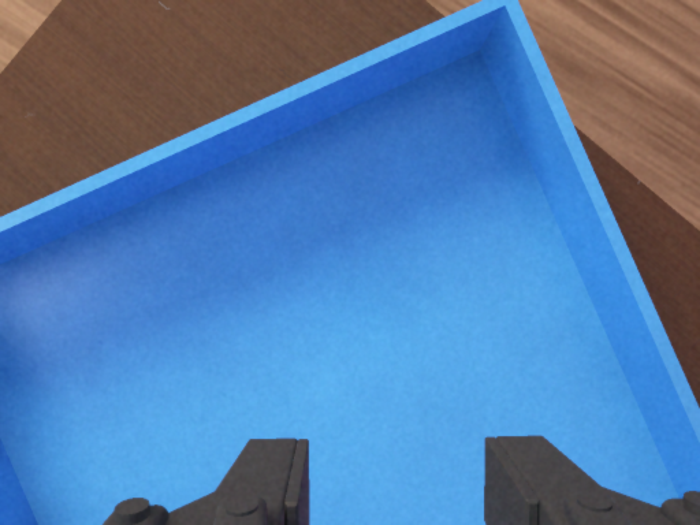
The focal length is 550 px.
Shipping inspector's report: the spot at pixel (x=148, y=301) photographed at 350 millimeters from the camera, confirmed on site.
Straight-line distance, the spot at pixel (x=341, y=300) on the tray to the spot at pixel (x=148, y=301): 124 millimeters.
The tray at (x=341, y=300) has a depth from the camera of 347 millimeters.
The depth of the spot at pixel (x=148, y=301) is 350 millimeters.
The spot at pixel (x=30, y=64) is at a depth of 355 millimeters.
